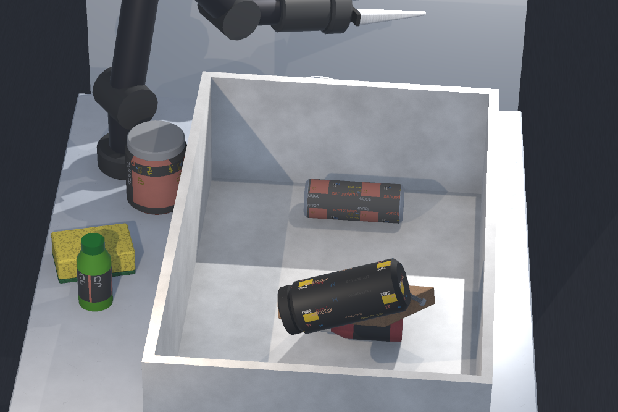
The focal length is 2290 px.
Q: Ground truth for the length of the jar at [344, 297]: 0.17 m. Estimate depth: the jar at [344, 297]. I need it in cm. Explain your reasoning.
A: Physical size = 17.0 cm (from the question)
Opposite edges: (280, 312), (408, 282)
Size in the image = √((408 - 280)² + (312 - 282)²) = 131 px
Distance = focal length × physical size / size in the image = 2290 × 17.0 / 131 = 297.2 cm
